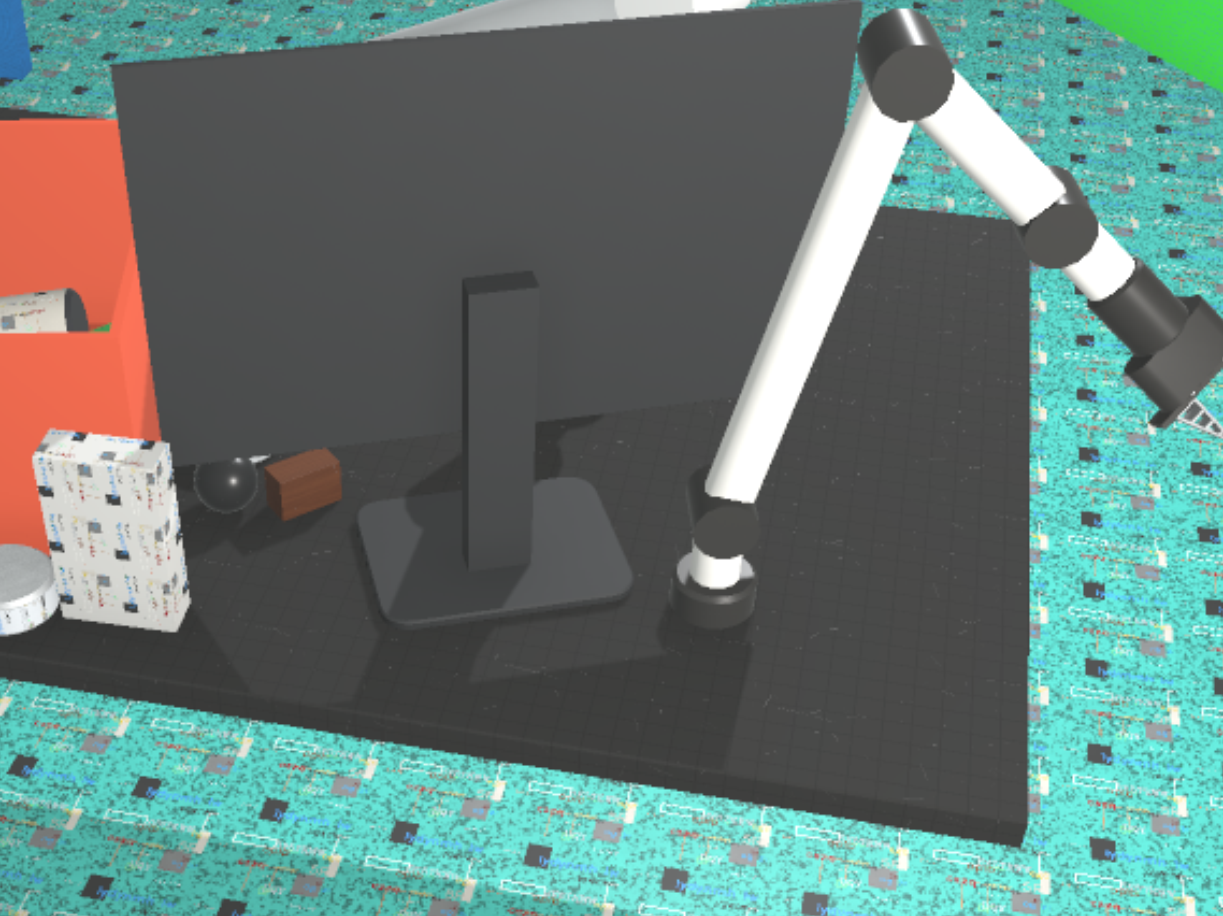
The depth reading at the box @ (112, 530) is 144 cm.
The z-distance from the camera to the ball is 159 cm.
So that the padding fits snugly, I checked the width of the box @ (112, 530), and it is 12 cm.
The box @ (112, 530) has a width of 12 cm.
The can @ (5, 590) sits 164 cm from the camera.
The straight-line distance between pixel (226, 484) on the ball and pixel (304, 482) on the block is 7 cm.
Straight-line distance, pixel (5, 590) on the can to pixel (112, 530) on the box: 13 cm.
